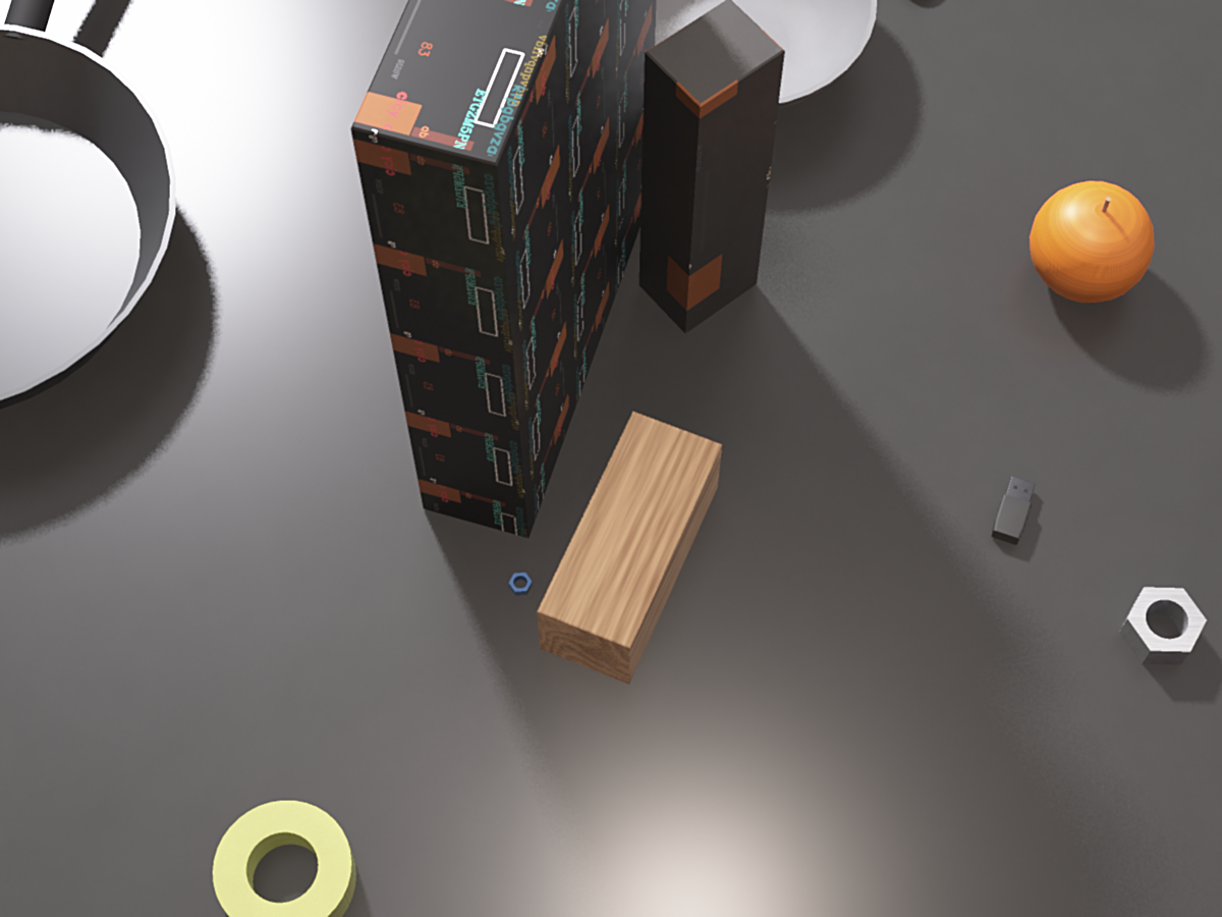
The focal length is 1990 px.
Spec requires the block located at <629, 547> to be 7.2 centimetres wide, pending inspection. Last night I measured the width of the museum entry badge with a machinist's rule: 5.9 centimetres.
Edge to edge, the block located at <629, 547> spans 5.3 centimetres.
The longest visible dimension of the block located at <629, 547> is 12 centimetres.
